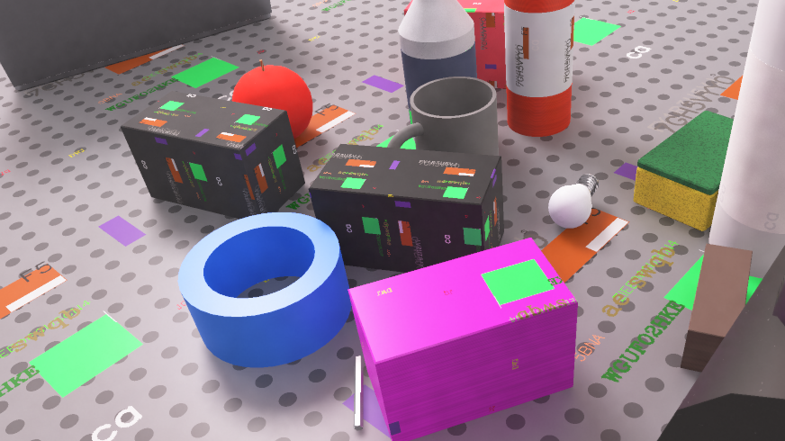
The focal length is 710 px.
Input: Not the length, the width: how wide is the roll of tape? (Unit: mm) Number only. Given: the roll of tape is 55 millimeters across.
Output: 55
